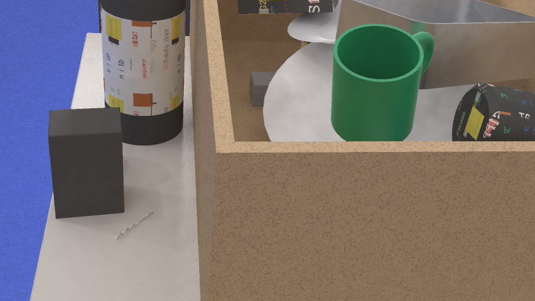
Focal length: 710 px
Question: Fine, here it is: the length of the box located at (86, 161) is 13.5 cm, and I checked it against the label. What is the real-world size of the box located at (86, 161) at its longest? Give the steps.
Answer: Physical span = 13.5 cm (from the question)
Answer: 13.5 cm
